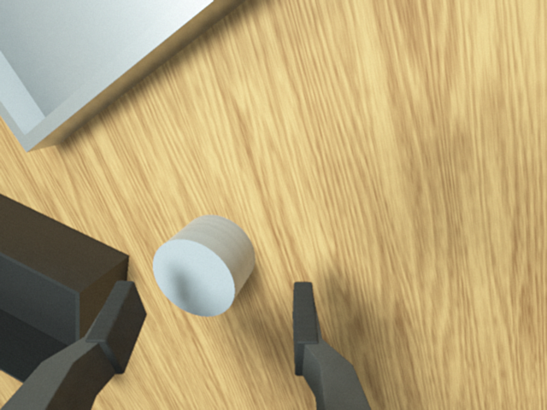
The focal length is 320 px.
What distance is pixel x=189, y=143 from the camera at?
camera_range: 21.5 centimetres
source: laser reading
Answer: 21.5 centimetres
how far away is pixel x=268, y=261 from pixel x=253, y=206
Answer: Approx. 4.4 centimetres
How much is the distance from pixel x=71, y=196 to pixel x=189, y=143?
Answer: Approx. 12.9 centimetres
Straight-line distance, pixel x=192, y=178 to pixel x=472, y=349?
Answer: Approx. 21.9 centimetres
